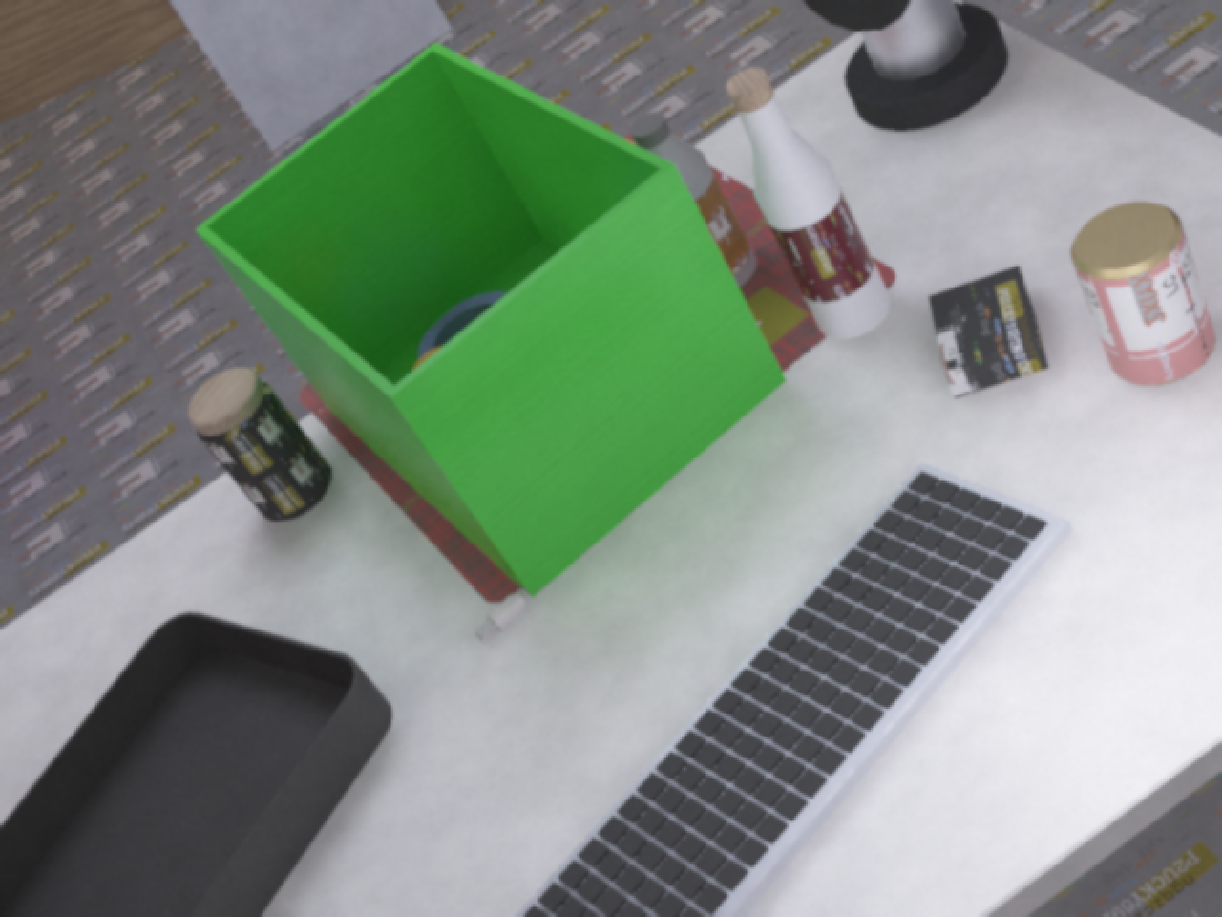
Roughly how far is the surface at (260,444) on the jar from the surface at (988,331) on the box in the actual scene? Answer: 0.6 m
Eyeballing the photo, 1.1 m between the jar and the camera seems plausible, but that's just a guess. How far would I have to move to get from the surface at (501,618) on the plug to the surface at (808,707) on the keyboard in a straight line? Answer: 0.3 m
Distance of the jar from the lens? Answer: 1.6 m
